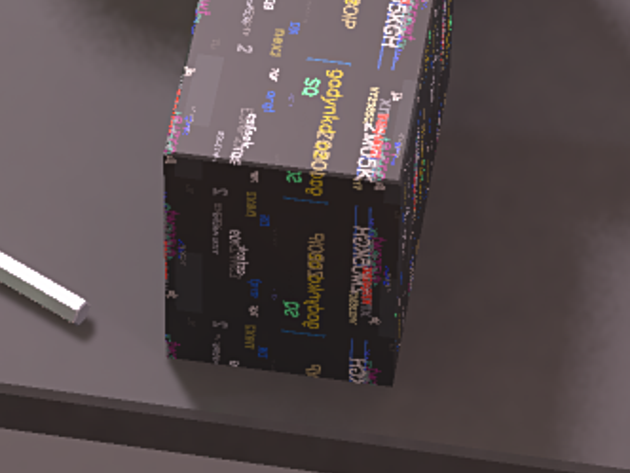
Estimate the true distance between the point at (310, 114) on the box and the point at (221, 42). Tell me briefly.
approx 0.03 m
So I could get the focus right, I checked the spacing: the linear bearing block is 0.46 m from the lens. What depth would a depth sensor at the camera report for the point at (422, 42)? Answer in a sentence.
Its depth is about 1.36 m.
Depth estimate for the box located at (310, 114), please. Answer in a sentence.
The depth is 1.34 m.
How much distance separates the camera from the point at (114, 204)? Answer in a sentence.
It's about 1.43 m away.
